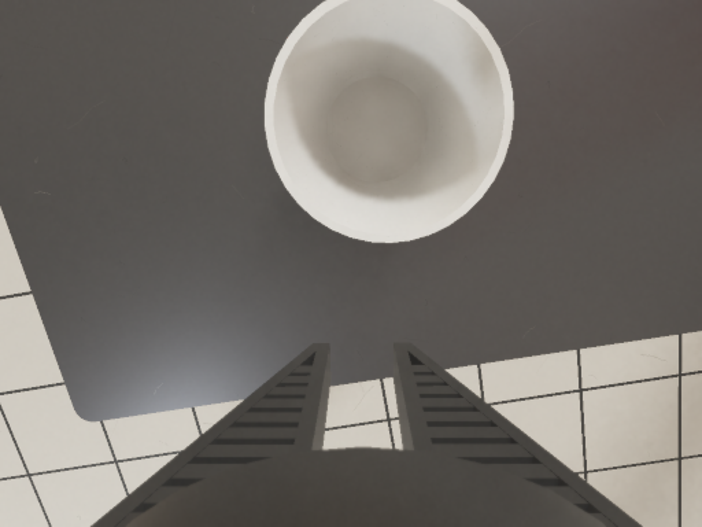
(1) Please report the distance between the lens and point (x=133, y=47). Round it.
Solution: 0.23 m
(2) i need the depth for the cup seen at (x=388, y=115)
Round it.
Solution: 0.23 m
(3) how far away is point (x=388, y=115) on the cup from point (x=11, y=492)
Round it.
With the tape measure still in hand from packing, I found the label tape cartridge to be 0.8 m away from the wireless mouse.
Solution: 0.34 m
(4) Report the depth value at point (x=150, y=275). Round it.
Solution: 0.26 m
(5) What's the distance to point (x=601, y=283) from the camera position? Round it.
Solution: 0.25 m
